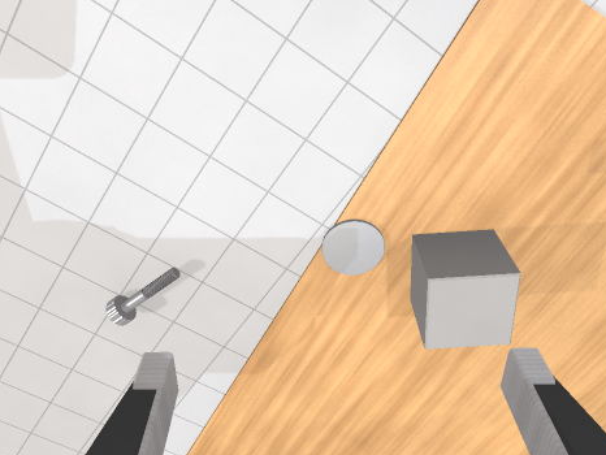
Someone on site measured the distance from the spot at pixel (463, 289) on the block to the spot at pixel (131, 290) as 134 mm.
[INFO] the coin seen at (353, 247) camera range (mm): 217
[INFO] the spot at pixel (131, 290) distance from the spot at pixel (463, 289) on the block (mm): 134
